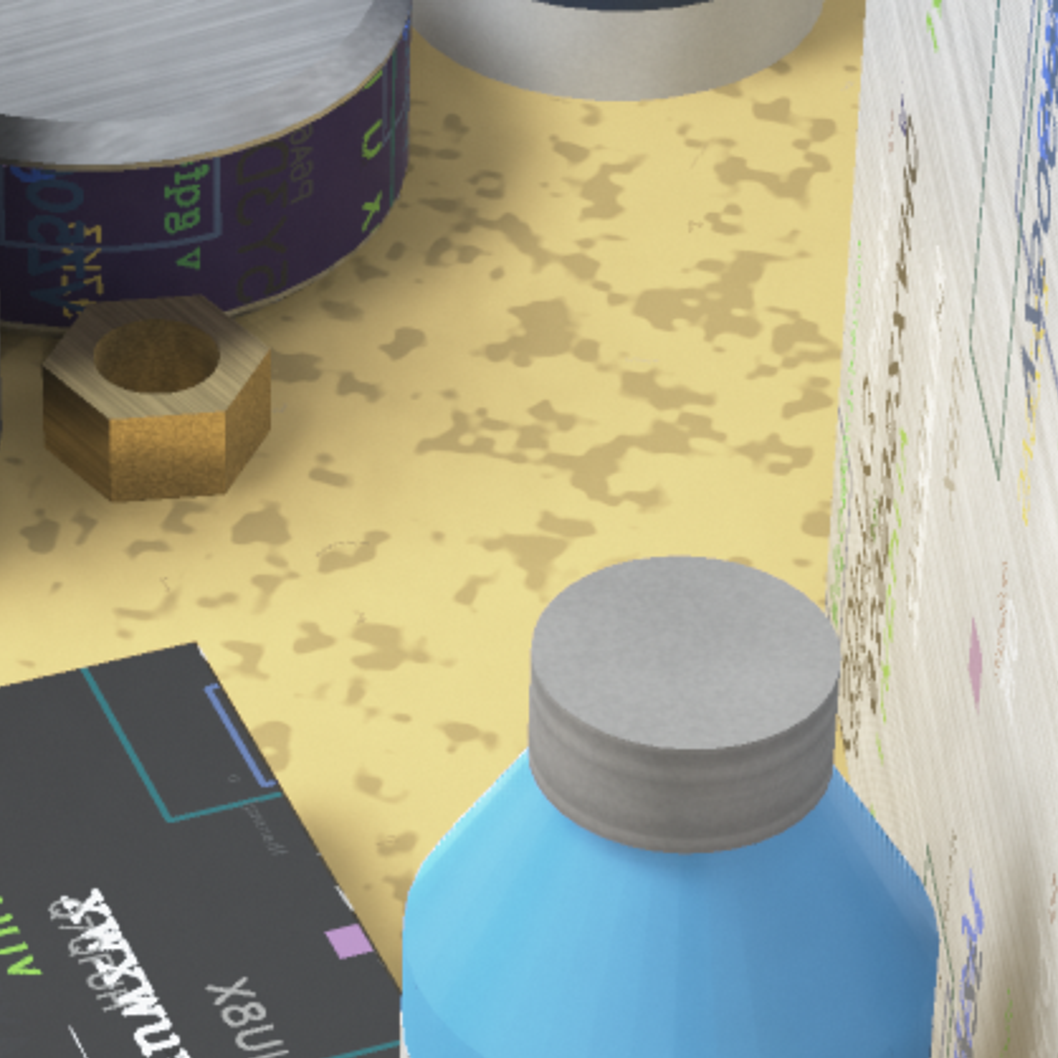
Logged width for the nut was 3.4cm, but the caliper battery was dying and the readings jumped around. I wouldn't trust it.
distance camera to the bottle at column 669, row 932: 63.9cm
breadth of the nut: 2.9cm
